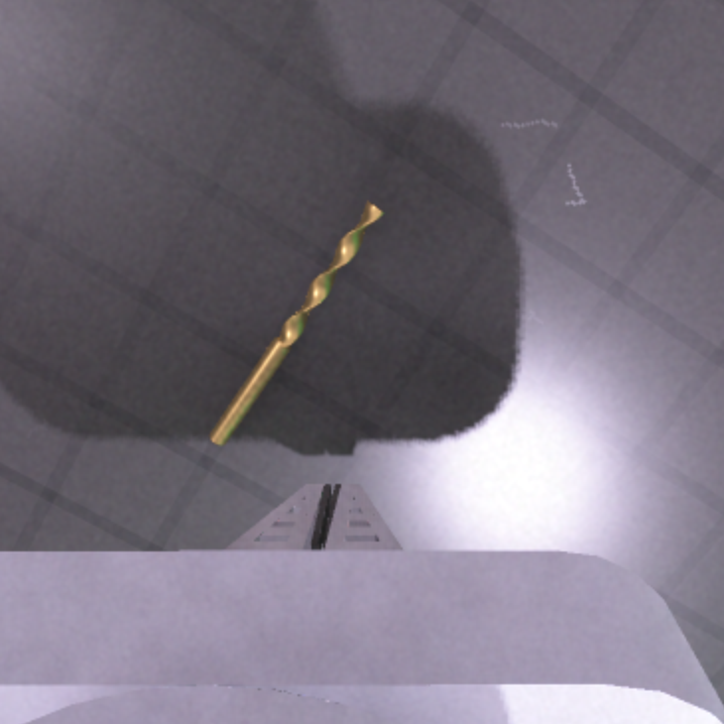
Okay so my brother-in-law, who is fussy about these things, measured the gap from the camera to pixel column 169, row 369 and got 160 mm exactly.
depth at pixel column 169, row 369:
160 mm.
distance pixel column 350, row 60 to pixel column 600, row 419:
98 mm.
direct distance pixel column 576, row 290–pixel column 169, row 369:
96 mm.
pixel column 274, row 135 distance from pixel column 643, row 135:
78 mm.
